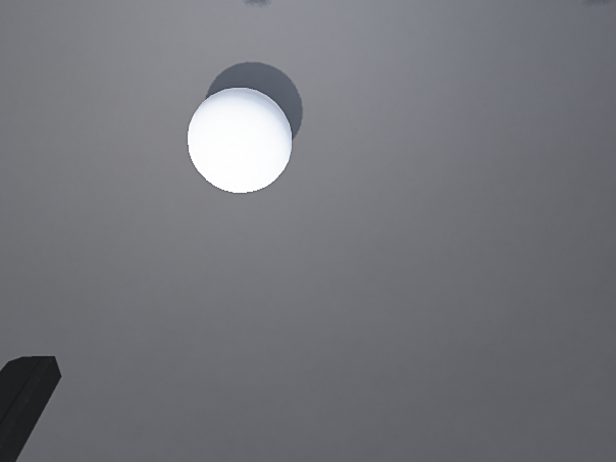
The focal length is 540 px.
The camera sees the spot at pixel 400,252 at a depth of 26 centimetres.
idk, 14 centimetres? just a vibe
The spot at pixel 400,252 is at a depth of 26 centimetres.
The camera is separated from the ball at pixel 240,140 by 19.1 centimetres.
